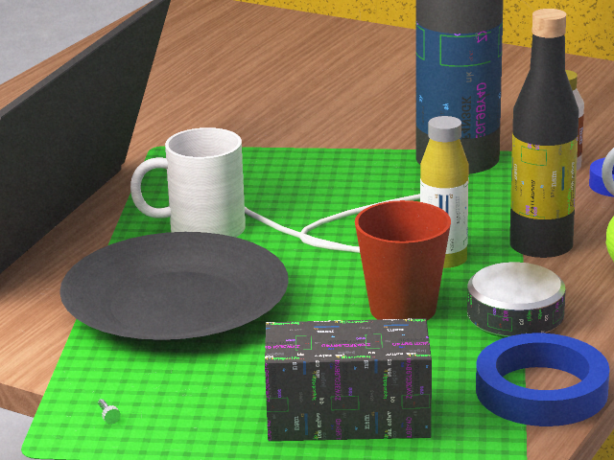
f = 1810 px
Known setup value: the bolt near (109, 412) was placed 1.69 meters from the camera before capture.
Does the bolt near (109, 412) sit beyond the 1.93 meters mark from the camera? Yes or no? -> no
